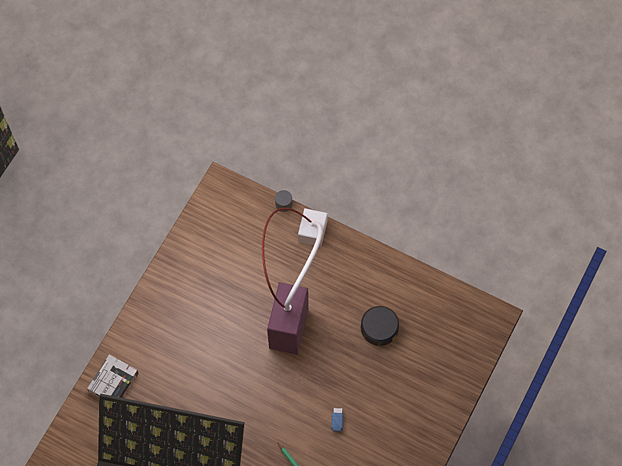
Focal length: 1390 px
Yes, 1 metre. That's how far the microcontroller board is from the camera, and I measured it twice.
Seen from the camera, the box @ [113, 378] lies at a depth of 3.06 metres.
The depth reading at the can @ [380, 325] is 3.09 metres.
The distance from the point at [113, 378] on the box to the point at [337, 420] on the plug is 0.5 metres.
